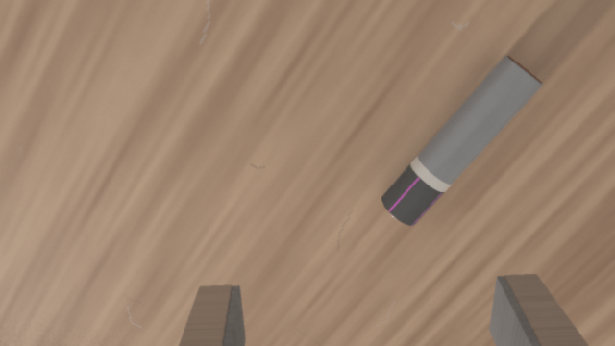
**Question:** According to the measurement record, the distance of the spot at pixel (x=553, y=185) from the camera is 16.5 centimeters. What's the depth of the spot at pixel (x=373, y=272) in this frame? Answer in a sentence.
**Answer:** Relative to the camera, the spot at pixel (x=373, y=272) sits at a depth of 17.9 centimeters.

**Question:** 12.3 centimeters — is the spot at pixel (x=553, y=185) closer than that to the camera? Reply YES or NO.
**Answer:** NO

